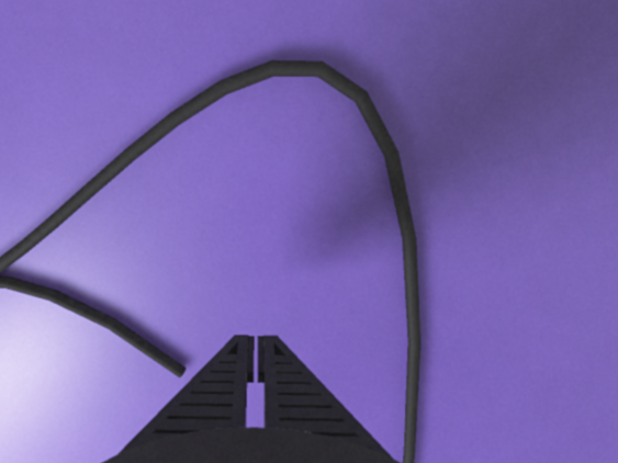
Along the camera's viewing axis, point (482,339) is 19 cm out.
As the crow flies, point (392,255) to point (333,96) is 6 cm.
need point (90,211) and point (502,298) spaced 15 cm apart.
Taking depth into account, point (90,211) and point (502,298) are 16 cm apart.
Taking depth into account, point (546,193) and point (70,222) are 17 cm apart.
